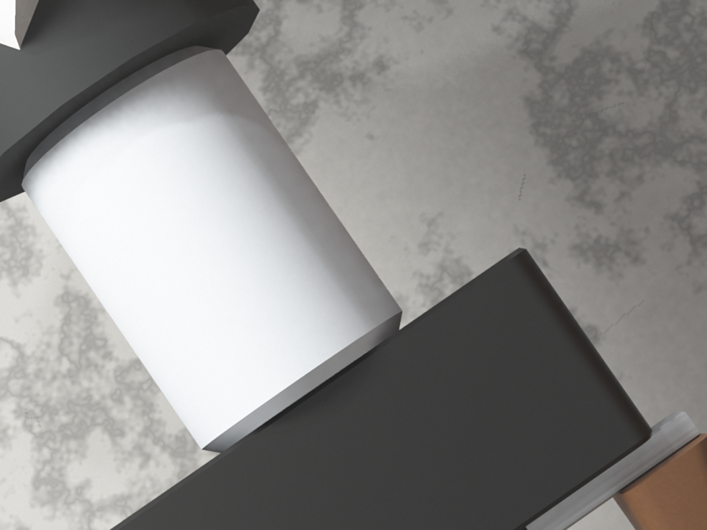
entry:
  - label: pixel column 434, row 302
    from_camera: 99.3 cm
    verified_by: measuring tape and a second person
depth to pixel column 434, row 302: 99.3 cm
